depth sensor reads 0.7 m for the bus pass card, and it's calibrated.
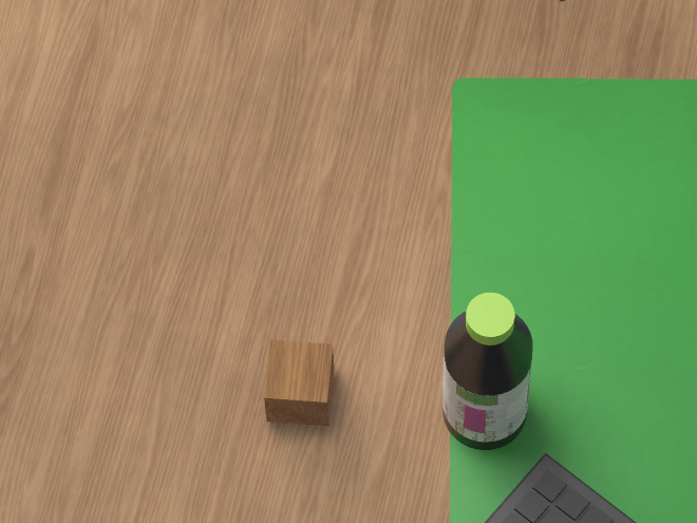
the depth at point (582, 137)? 2.15 m
